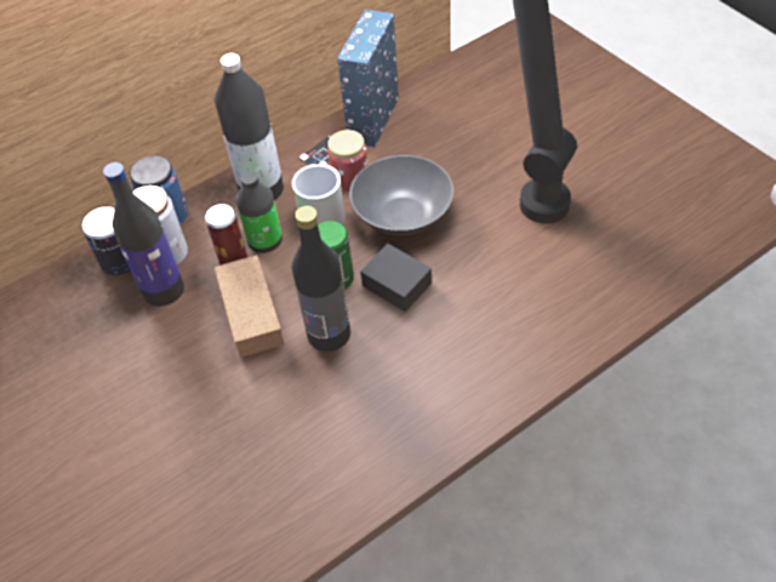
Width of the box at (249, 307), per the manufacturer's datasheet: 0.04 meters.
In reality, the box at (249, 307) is 0.04 meters wide.
